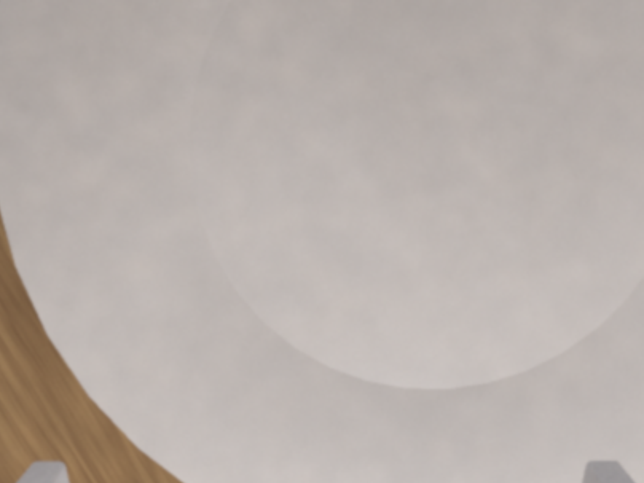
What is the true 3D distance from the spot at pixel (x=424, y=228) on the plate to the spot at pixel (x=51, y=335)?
4.7 in
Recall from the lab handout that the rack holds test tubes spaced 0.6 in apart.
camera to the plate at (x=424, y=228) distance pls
6.4 in
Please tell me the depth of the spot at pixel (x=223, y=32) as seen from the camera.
6.2 in
